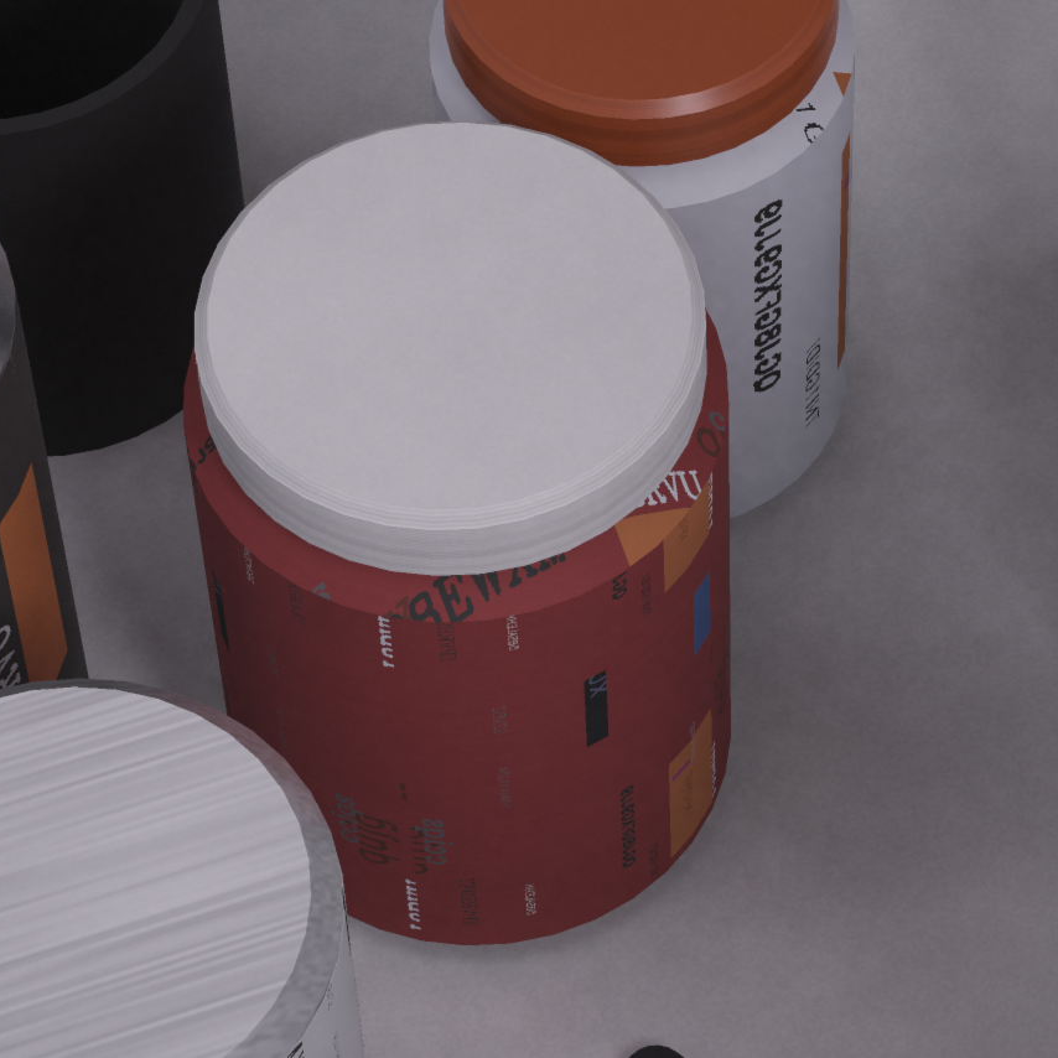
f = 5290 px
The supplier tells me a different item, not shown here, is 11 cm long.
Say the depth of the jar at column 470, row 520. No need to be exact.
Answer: 72 cm
